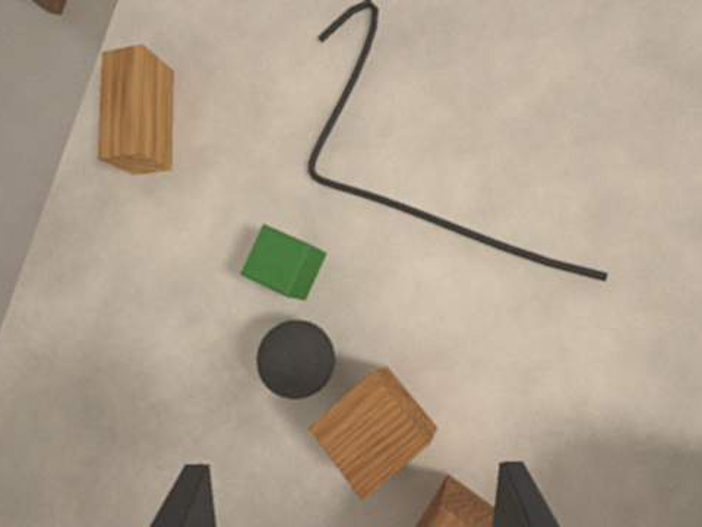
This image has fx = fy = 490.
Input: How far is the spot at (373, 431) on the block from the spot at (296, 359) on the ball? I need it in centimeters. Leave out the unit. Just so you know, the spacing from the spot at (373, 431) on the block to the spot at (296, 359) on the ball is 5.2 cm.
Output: 5.2
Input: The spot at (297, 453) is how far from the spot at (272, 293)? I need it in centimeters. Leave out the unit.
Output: 9.4
